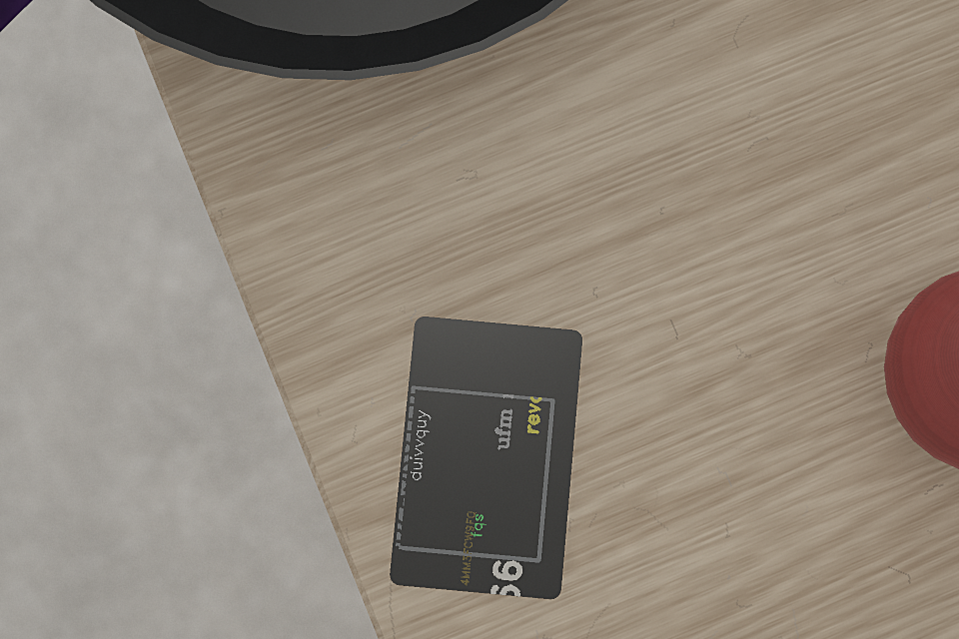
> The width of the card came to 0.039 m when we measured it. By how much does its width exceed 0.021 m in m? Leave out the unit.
0.018
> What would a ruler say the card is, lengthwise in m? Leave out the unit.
0.062
